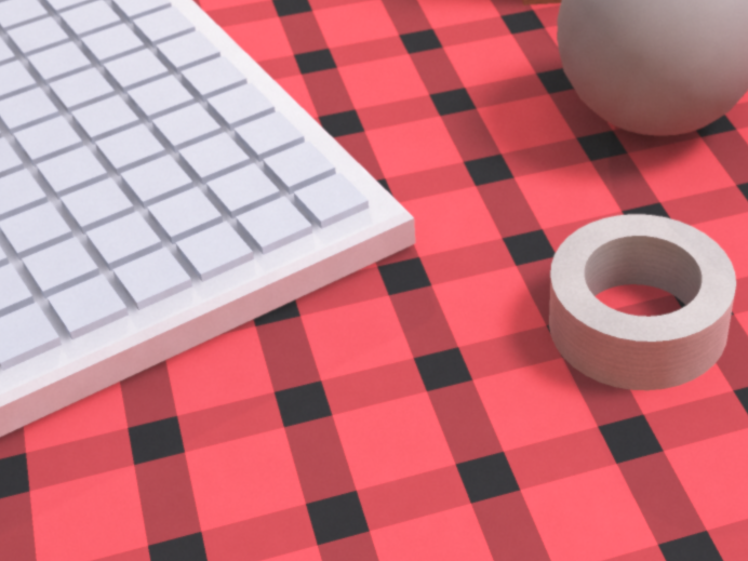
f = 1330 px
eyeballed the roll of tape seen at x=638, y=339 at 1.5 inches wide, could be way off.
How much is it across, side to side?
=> I'd estimate 1.9 inches.
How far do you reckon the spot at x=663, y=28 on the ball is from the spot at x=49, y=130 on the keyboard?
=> Roughly 7.5 inches.
